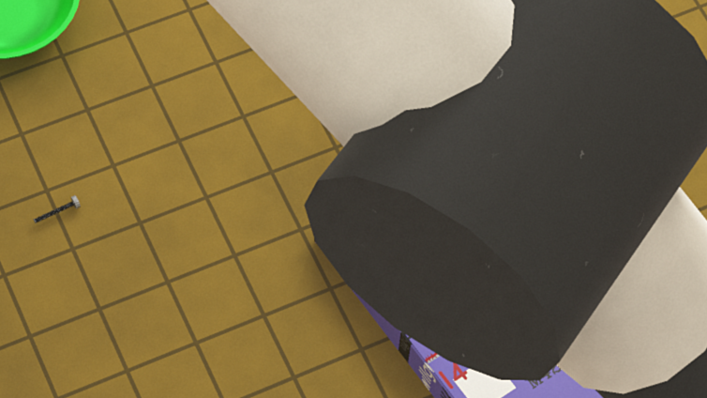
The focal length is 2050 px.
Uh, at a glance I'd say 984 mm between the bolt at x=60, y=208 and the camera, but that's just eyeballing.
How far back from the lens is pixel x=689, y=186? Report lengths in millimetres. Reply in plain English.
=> Approximately 1149 mm.
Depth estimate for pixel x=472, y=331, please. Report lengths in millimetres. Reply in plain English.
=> 499 mm from the camera.
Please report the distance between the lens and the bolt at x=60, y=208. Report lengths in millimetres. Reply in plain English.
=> 1123 mm, roughly.
